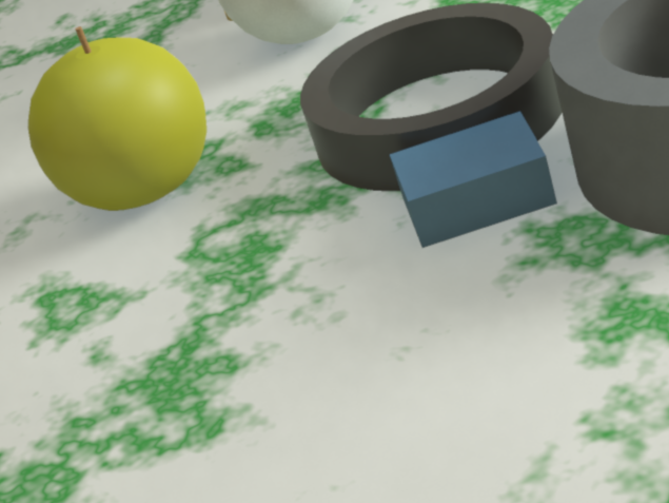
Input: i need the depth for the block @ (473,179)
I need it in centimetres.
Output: 51.6 cm
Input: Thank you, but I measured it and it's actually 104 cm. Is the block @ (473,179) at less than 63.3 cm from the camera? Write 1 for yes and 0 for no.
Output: 0
